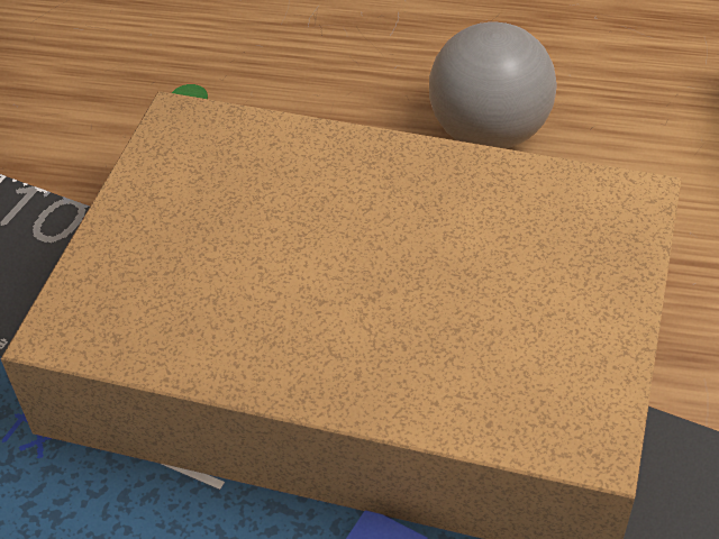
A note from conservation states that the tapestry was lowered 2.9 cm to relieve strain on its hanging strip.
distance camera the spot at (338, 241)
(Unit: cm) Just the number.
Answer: 44.5
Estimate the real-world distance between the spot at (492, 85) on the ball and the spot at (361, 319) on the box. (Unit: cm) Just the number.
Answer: 13.8
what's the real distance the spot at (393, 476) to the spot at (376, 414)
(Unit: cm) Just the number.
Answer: 2.4
